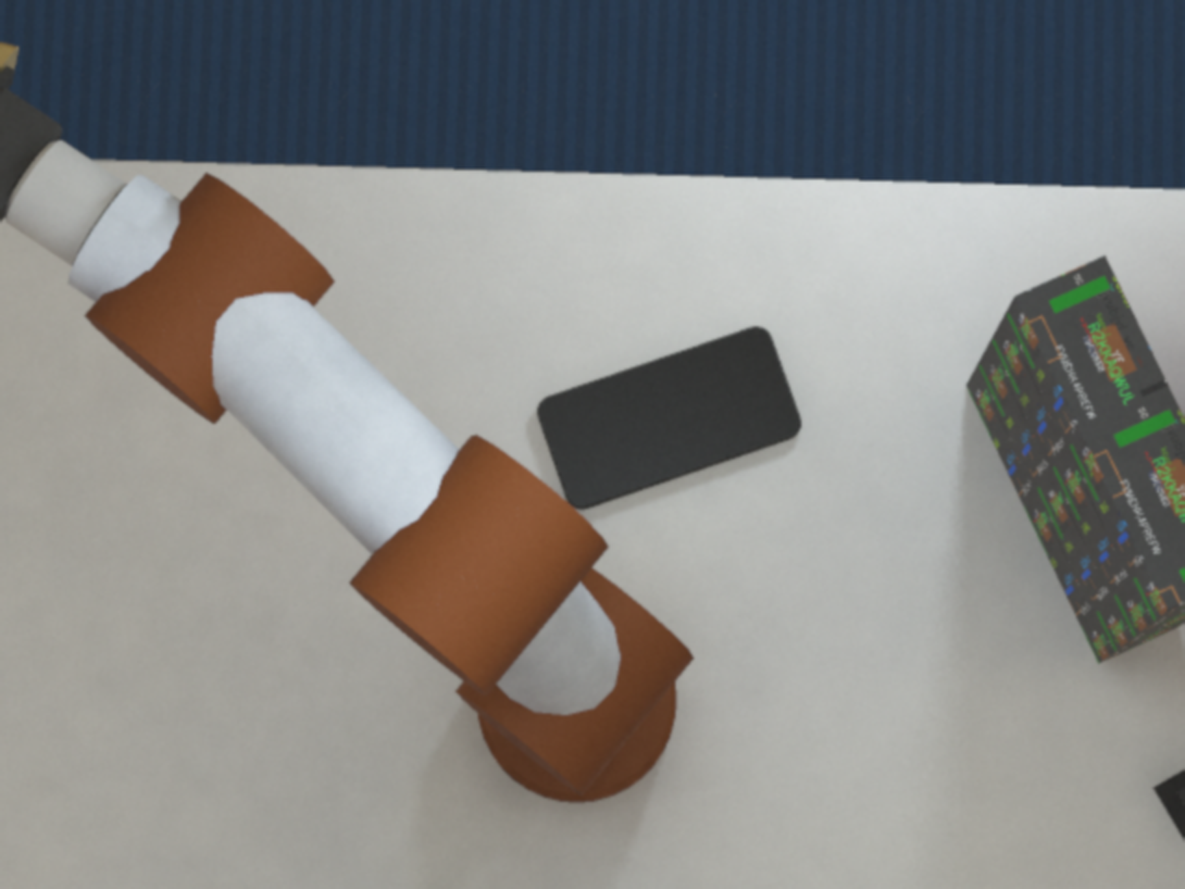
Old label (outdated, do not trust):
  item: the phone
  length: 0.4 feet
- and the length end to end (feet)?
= 0.5
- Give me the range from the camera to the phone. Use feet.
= 8.1
